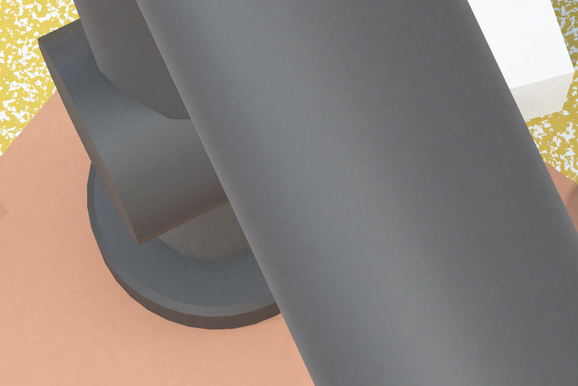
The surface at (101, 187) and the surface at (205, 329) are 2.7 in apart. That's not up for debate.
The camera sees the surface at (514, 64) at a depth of 31.1 in.
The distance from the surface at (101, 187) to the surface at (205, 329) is 2.7 in.
